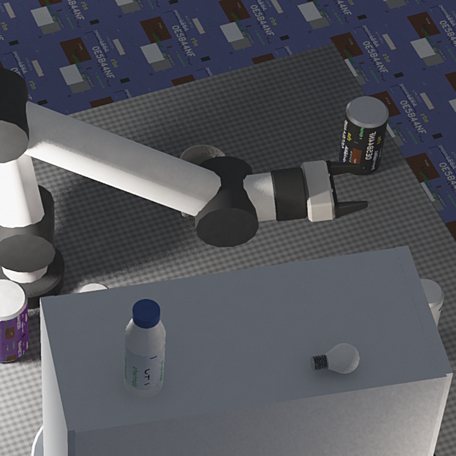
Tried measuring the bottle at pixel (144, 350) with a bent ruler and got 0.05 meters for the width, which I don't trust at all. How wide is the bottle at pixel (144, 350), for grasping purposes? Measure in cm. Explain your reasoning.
Distance from the camera ≈ 223.8 cm
Edge pixels: (125, 347), (164, 349)
Apparent size = √((164 - 125)² + (349 - 347)²) = 39 px
Focal length ≈ 2070 px
Actual size = distance from the camera · apparent size / focal length = 223.8 · 39 / 2070 = 4.2 cm
